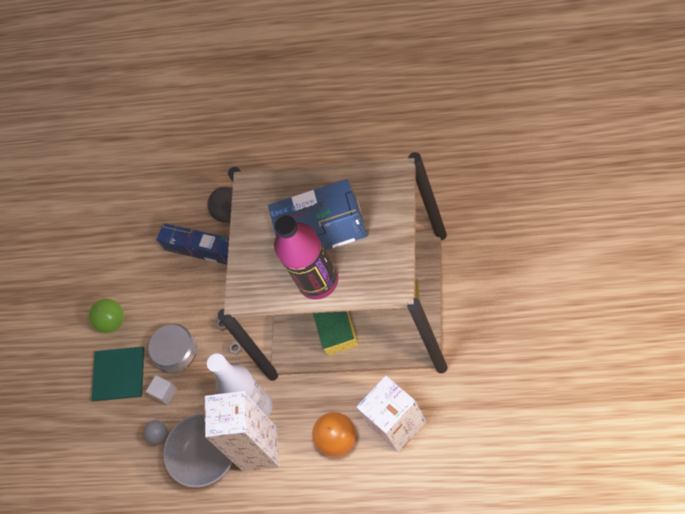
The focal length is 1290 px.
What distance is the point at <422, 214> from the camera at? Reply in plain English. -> The z-distance from the camera to the point at <422, 214> is 2.32m.
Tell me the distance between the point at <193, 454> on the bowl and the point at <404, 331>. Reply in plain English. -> Going straight from the point at <193, 454> on the bowl to the point at <404, 331> covers 0.42m.
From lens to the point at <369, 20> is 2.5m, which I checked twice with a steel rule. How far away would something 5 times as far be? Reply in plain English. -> It works out to 12.5m.
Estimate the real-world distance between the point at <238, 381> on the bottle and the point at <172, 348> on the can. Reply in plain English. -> Measured point to point, the point at <238, 381> on the bottle and the point at <172, 348> on the can are 0.24m apart.
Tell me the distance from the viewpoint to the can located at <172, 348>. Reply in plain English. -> The distance between the lens and the can located at <172, 348> is 2.26m.
